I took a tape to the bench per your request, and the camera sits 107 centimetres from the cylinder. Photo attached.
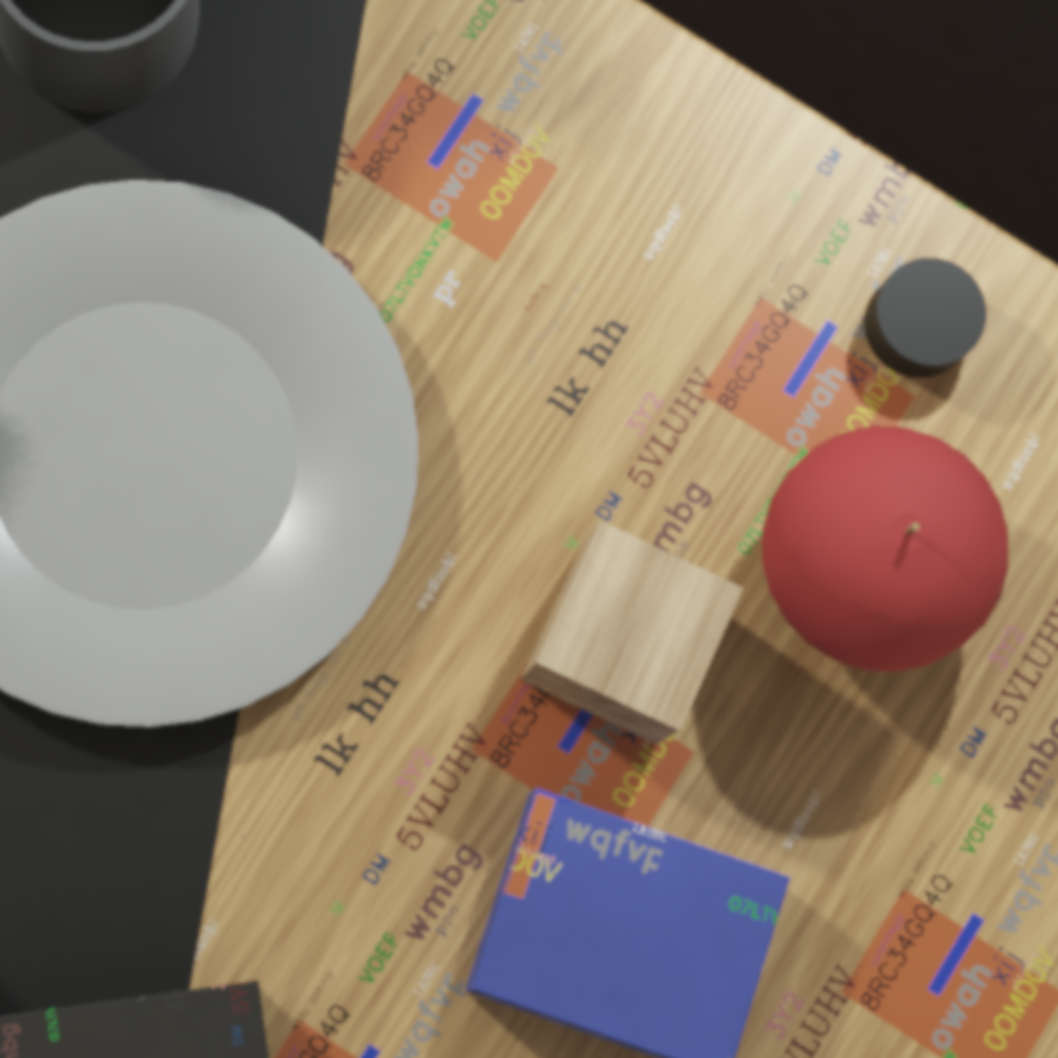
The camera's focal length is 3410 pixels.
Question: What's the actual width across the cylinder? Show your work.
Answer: Distance from the camera ≈ 107.0 cm (your figure)
Endpoints: (881, 361), (969, 273)
Size in the image = √((969 − 881)² + (361 − 273)²) = 124 px
True size = distance from the camera × size in the image ÷ focal length = 107.0 × 124 ÷ 3410 = 3.9 cm
